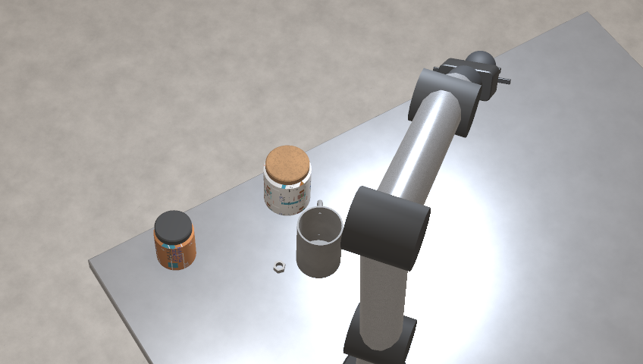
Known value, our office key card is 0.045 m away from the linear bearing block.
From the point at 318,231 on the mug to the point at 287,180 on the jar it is 0.11 m.
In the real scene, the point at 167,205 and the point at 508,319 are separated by 1.14 m, point to point.
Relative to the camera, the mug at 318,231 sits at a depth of 2.33 m.
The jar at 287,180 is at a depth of 2.29 m.
